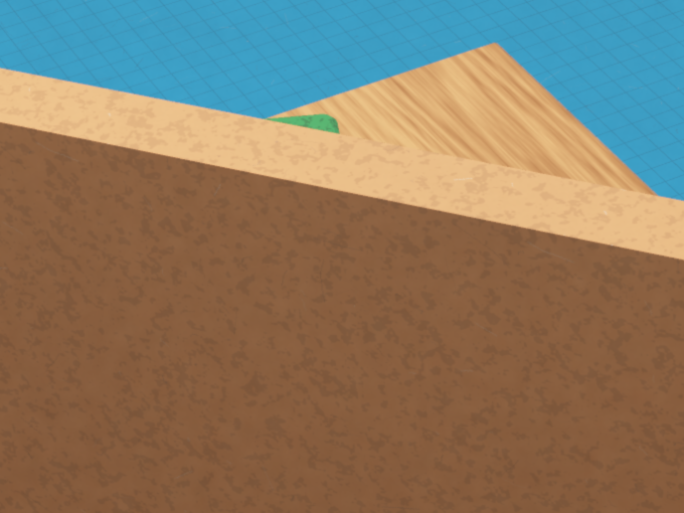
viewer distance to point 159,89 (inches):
75.9
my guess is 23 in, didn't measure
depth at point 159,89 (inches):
75.9
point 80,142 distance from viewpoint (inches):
11.8
